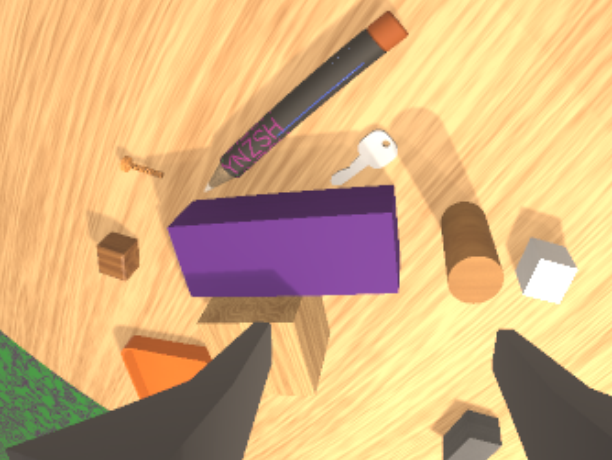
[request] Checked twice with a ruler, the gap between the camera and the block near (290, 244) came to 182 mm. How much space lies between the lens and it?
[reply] That's 182 mm.
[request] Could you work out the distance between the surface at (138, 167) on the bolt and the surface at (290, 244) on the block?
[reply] I get 87 mm.
